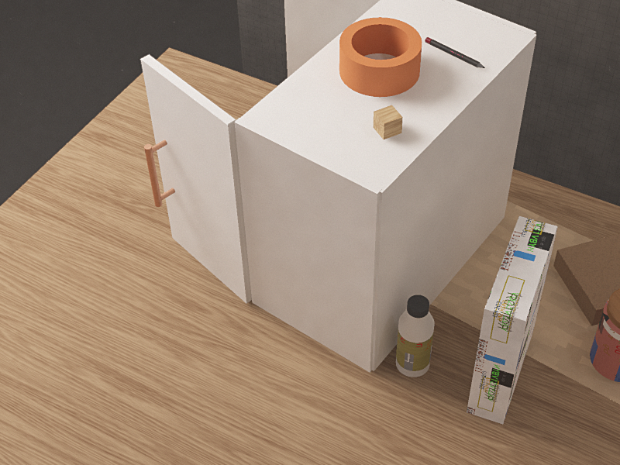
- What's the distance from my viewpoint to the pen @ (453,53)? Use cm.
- 136 centimetres
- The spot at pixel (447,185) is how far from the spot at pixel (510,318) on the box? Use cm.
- 22 centimetres
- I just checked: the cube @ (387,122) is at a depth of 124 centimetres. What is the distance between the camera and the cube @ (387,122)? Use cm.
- 124 centimetres
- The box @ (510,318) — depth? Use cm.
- 124 centimetres
